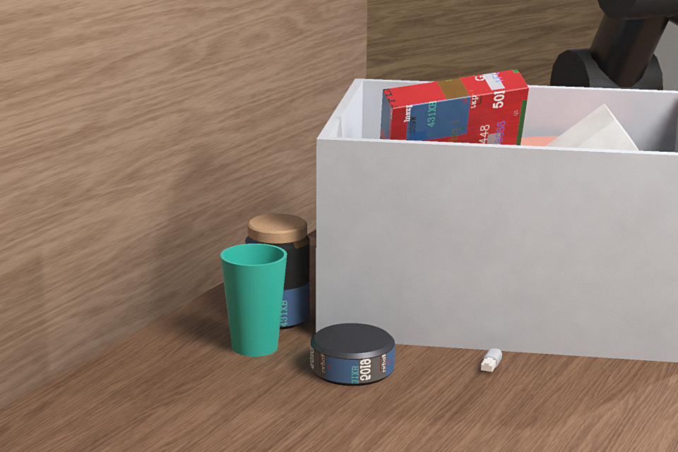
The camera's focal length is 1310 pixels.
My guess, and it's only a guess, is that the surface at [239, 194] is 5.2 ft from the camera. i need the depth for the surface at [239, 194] about 7.1 ft
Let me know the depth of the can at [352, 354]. about 4.2 ft
